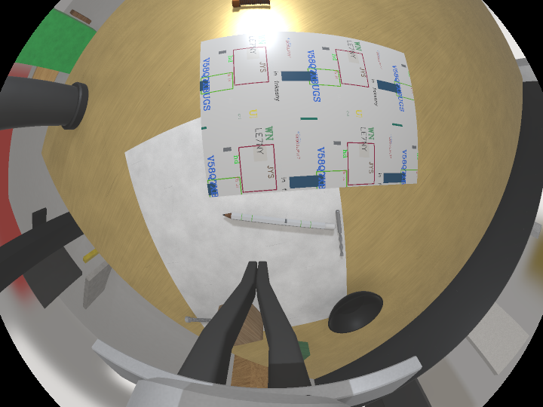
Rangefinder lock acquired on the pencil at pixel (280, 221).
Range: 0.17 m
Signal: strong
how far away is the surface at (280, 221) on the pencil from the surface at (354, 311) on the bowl It comes to 0.186 m.
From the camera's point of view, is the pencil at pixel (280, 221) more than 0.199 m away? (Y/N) N.
